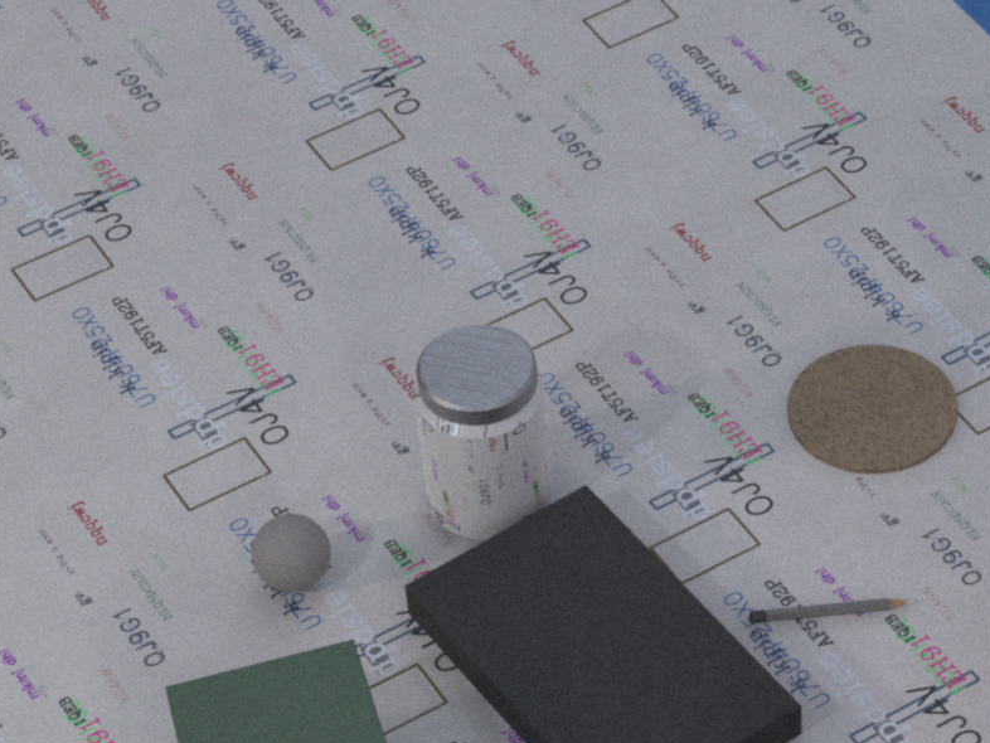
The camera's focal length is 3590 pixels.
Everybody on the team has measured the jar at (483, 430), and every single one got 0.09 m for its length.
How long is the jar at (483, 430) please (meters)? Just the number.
0.09
